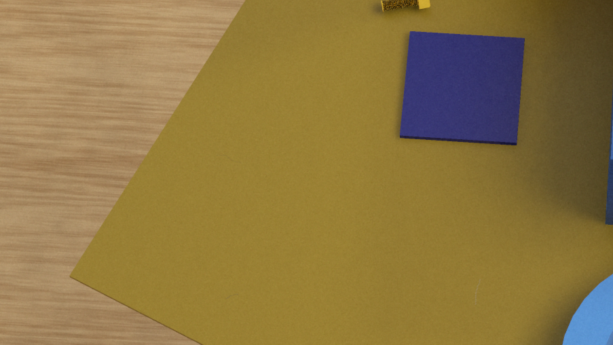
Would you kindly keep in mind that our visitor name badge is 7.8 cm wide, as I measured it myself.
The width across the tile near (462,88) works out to 5.5 cm.
